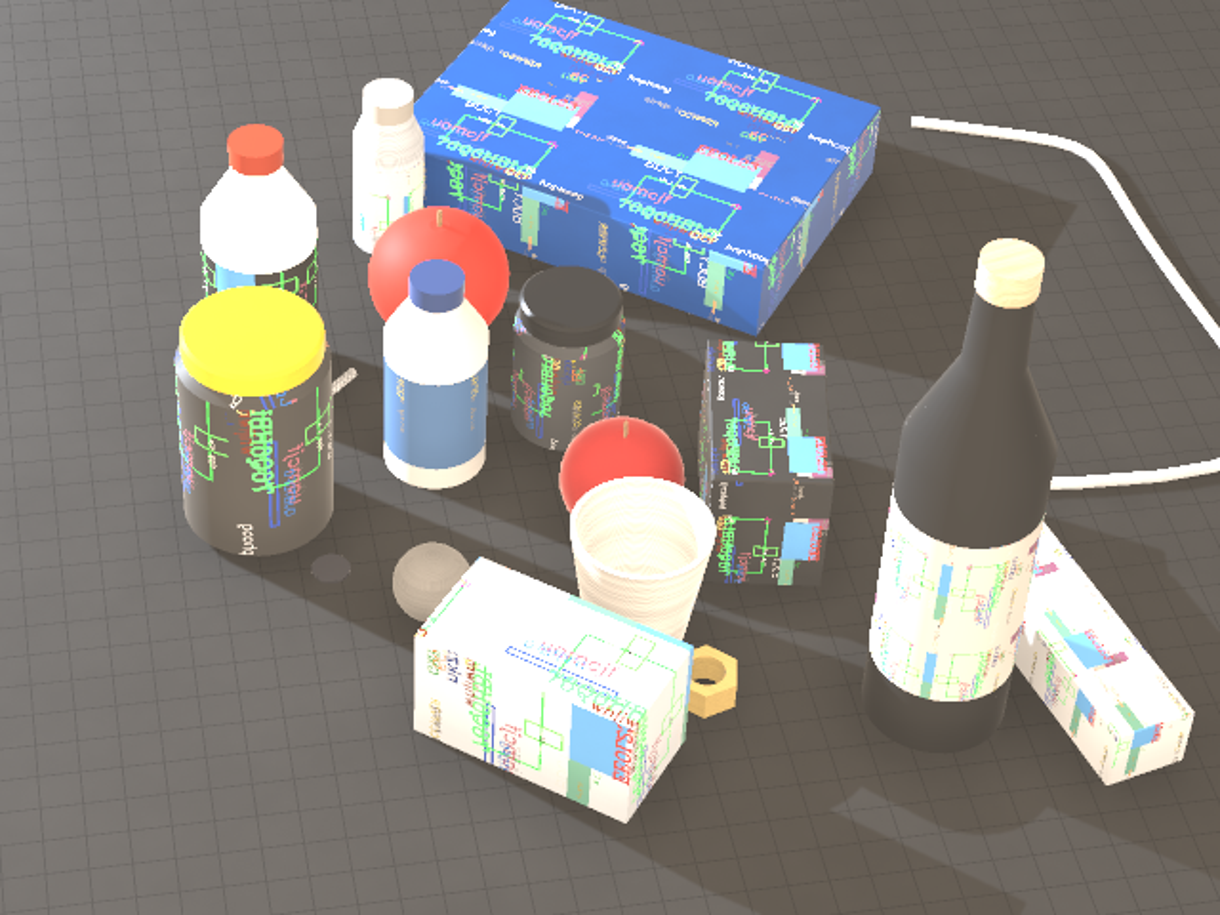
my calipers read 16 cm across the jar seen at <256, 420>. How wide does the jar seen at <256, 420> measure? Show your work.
Real size = 16.0 cm (from the question)
Answer: 16.0 cm
